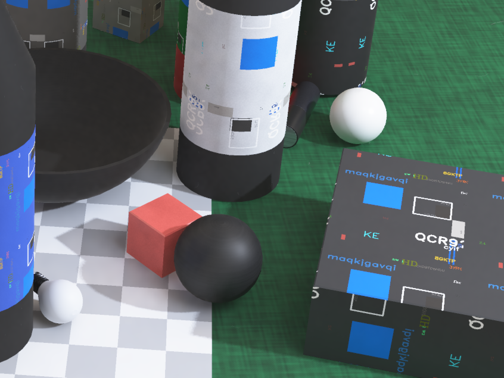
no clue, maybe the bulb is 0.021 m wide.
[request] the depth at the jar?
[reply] 1.088 m
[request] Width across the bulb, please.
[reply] 0.028 m
